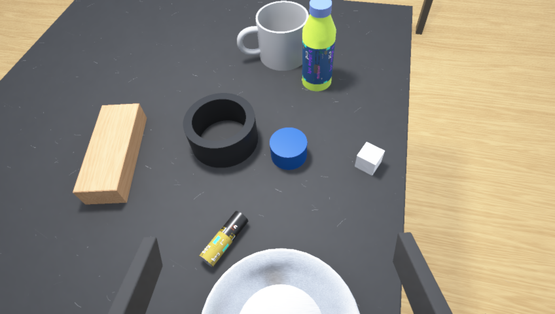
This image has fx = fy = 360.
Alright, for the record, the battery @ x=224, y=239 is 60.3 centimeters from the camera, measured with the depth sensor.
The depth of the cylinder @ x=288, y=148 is 68.2 centimeters.
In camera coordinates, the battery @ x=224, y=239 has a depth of 60.3 centimeters.
